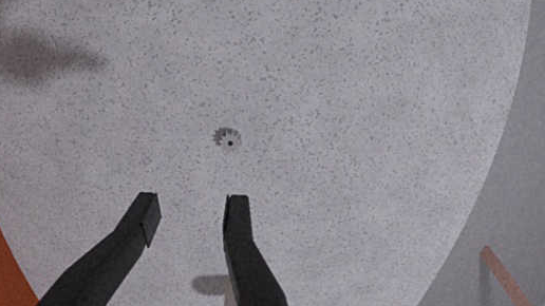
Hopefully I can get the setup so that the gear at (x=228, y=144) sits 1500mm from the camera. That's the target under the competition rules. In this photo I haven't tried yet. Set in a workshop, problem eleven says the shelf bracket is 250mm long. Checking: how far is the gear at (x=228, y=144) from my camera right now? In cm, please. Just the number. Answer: 32.2
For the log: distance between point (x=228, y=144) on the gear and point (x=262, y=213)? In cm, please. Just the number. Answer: 10.9
